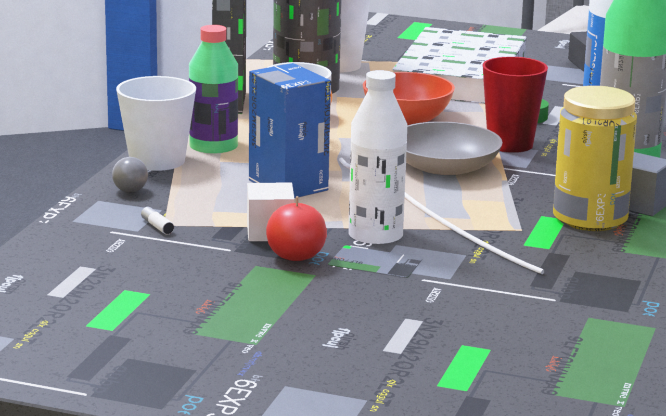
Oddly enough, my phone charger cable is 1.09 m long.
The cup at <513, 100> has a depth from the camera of 2.16 m.
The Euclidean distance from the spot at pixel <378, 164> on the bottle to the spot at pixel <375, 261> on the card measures 0.1 m.
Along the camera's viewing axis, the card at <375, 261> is 1.88 m out.
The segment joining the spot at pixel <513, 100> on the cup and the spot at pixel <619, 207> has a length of 0.25 m.
